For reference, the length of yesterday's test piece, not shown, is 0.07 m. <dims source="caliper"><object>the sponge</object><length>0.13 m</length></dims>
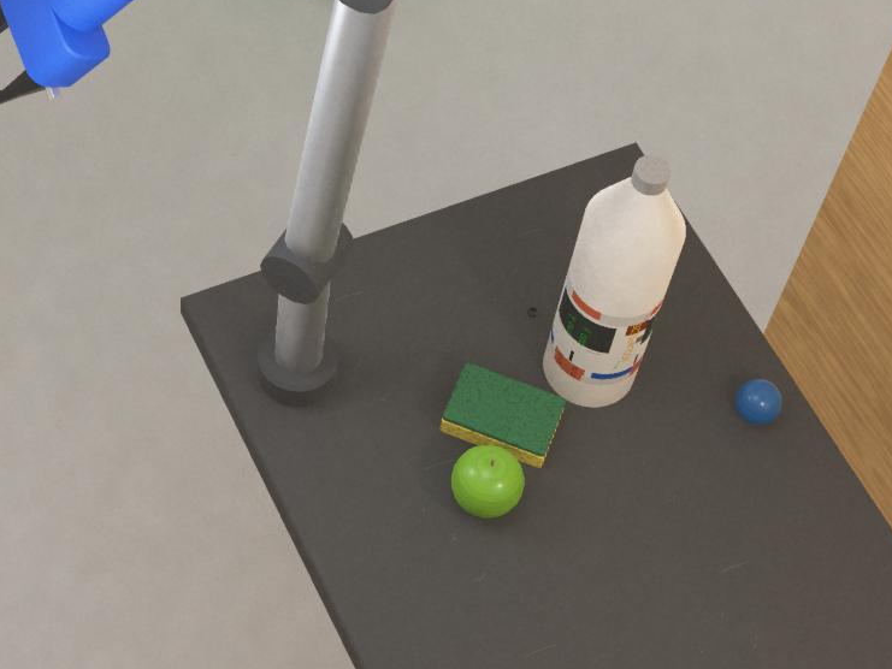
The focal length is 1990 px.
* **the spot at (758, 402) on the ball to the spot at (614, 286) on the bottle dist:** 0.3 m
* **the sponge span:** 0.13 m
